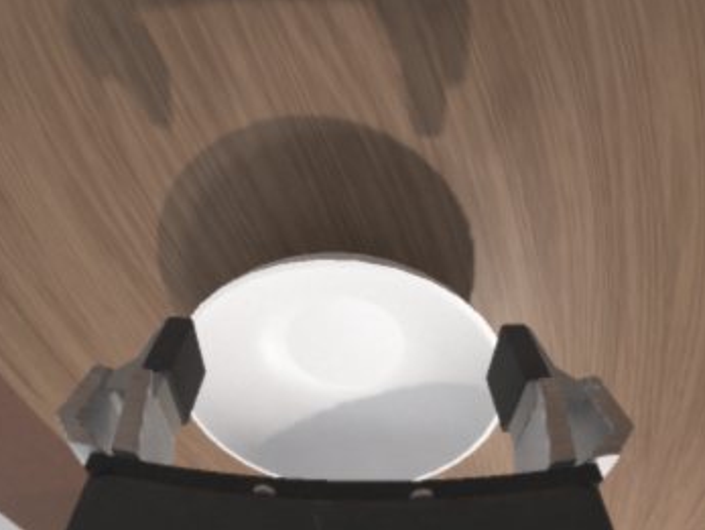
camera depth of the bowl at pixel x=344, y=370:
0.25 metres
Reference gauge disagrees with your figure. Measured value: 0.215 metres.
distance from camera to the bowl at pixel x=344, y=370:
0.215 metres
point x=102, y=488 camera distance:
0.063 metres
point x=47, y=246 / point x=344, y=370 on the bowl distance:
0.173 metres
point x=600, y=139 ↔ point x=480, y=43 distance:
0.063 metres
